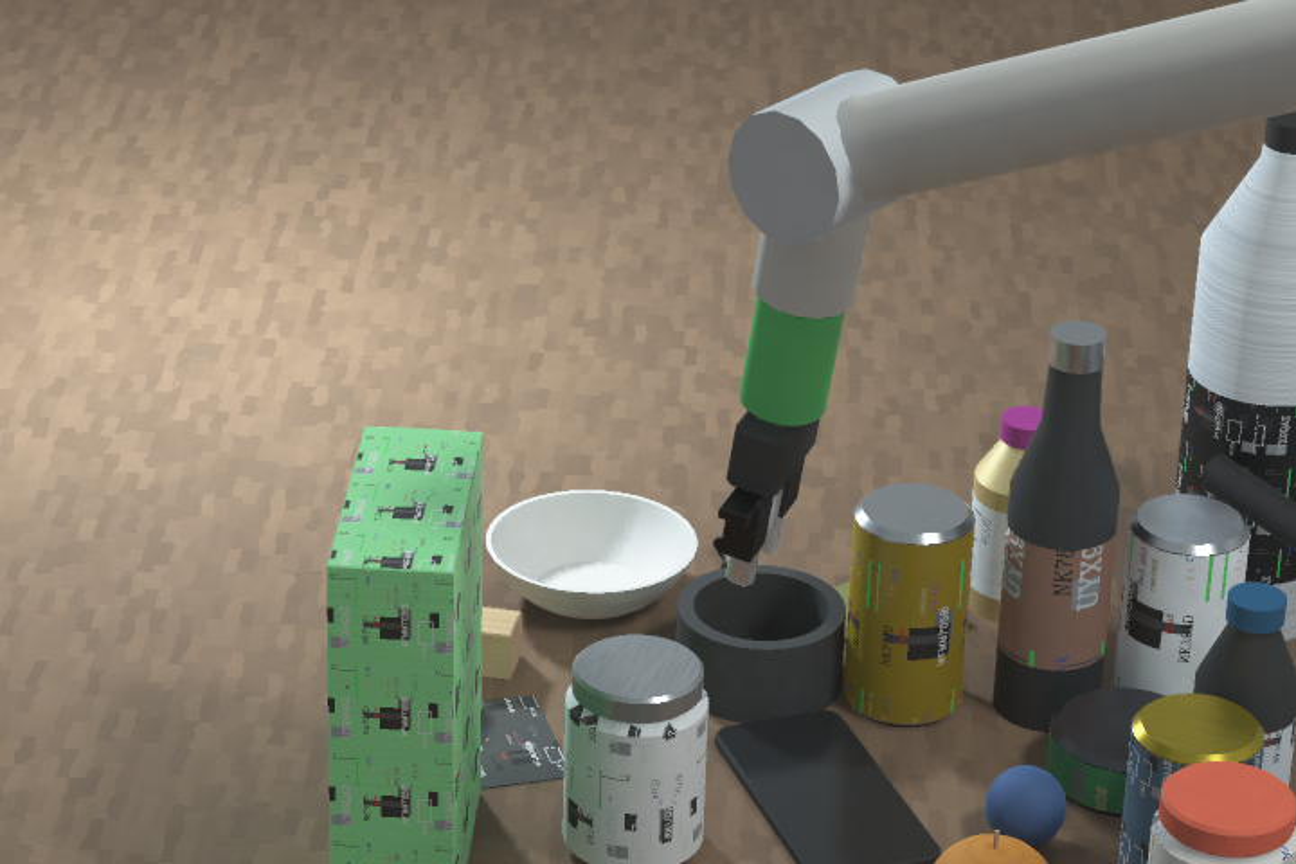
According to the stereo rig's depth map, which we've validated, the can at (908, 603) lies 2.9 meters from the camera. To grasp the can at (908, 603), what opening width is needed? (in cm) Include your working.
Distance = 290.0 cm (from the question)
Edges: (850, 601), (967, 608)
Apparent size = √((967 − 850)² + (608 − 601)²) = 117 px
Focal length ≈ 3900 px
True size = distance × apparent size ÷ focal length = 290.0 × 117 ÷ 3900 = 8.7 cm
